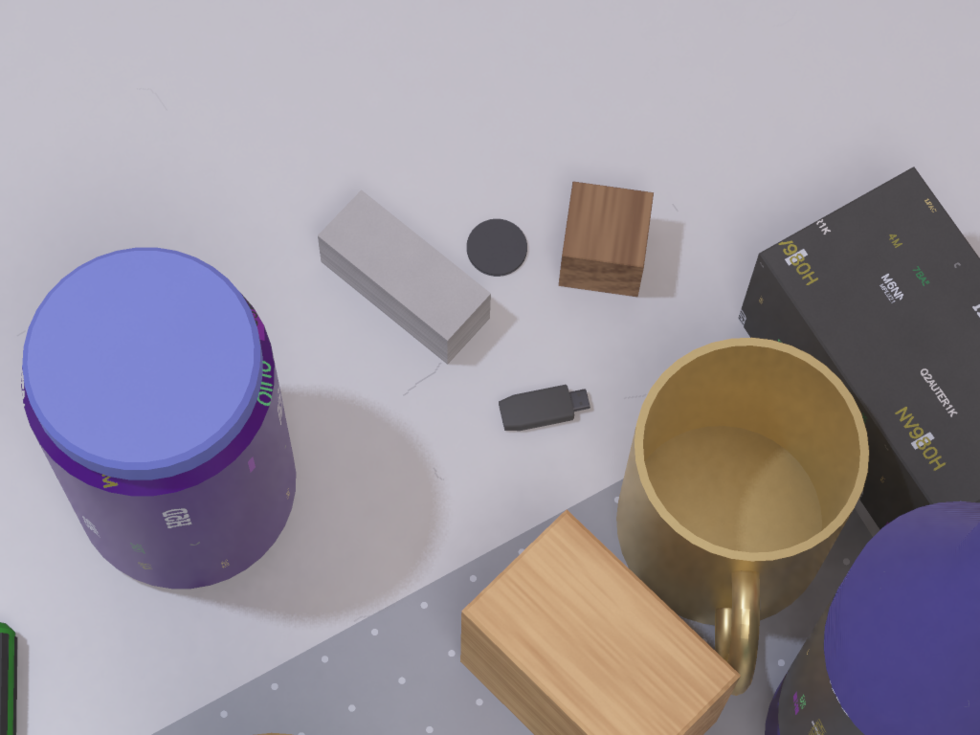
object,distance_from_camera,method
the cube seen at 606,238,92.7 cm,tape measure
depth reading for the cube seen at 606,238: 92.7 cm
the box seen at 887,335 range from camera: 87.5 cm
